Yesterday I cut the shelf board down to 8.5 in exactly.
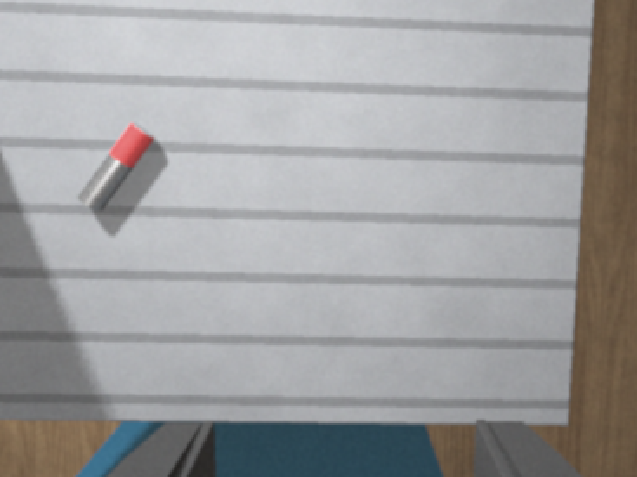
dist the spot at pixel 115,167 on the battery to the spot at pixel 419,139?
approx 8.5 in

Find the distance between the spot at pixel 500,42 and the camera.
Its depth is about 13.4 in.

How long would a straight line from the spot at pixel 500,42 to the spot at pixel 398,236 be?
6.4 in

